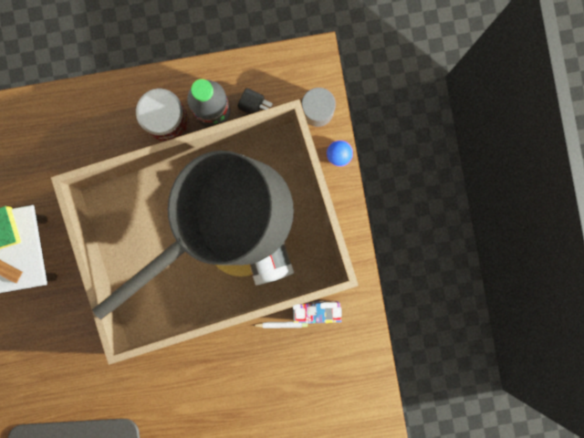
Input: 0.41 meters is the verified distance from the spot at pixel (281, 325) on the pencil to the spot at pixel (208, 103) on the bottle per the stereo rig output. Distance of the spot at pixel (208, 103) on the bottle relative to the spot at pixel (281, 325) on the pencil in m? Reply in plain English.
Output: According to the information above, 0.41 meters.
